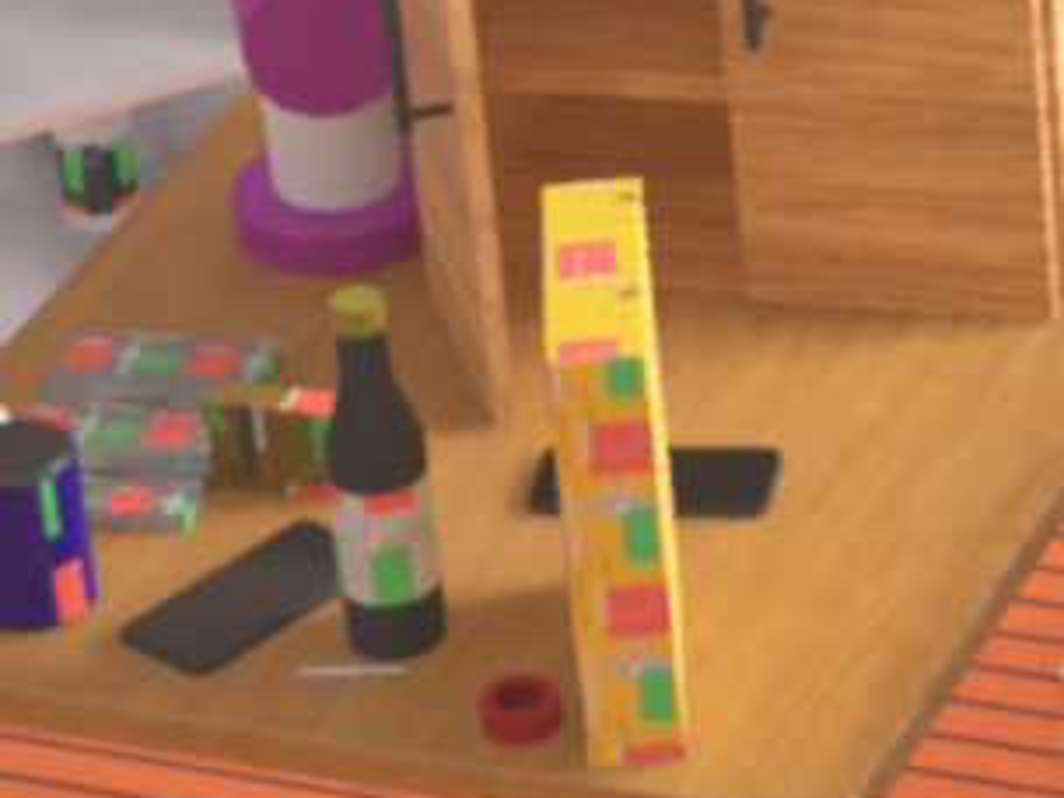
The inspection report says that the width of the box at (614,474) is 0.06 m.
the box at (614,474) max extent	0.33 m
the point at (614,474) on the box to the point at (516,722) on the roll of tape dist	0.19 m
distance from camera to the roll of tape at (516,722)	3.79 m
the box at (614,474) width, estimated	0.06 m
